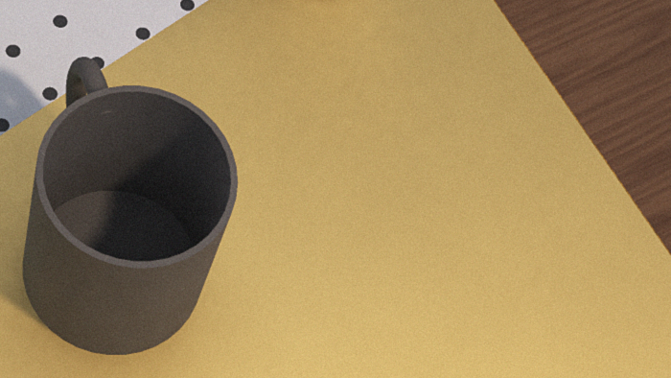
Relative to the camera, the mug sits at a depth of 32.6in.
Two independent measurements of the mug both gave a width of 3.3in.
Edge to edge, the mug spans 3.3in.
